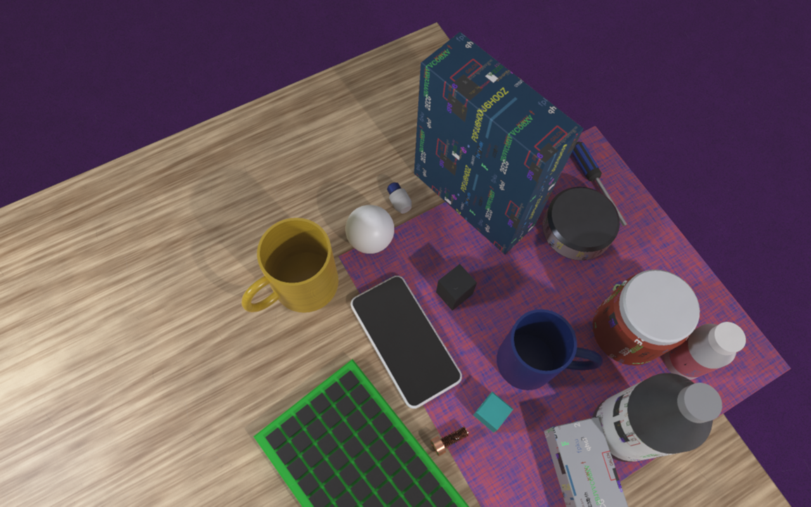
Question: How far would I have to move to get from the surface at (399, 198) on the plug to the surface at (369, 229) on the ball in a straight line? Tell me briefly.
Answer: 7.3 centimeters

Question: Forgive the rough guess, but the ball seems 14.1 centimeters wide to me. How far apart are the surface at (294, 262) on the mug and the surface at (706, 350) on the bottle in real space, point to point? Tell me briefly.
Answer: They're about 45.2 centimeters apart.

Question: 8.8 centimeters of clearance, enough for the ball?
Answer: yes

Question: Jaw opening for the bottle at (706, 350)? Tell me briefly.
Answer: 4.3 centimeters, roughly.

